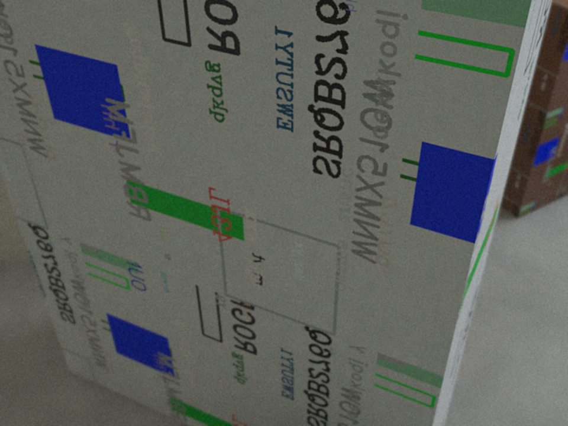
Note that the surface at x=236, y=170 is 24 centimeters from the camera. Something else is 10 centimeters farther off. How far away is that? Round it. 34 centimeters
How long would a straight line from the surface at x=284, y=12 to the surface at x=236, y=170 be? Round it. 6 centimeters
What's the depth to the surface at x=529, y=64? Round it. 21 centimeters
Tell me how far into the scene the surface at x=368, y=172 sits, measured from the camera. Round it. 21 centimeters
